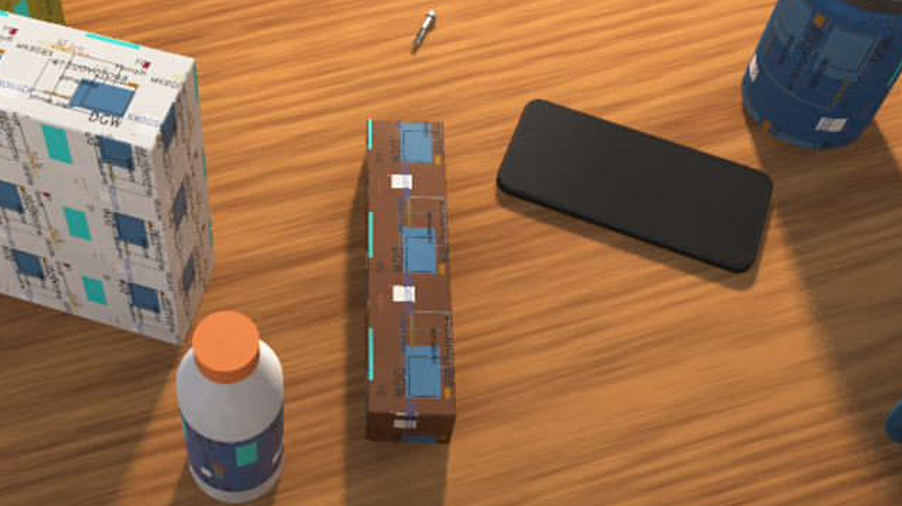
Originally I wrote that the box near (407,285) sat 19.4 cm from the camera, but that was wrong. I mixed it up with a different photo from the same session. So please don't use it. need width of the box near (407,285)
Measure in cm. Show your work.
Depth ≈ 68.9 cm
Edge pixels: (364, 282), (449, 282)
Size in the image = 449 - 364 = 85 px
Focal length ≈ 1260 px
Physical size = depth × size in the image / focal length = 68.9 × 85 / 1260 = 4.6 cm
